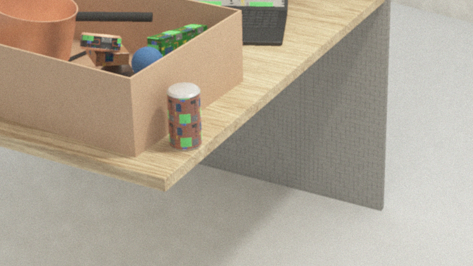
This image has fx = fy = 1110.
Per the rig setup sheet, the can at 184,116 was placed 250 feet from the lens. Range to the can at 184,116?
That 250 feet doesn't fit this picture. I'd estimate 7.1 feet.
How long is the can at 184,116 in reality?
0.4 feet
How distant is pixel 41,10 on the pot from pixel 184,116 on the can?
1.9 feet
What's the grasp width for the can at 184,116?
0.2 feet
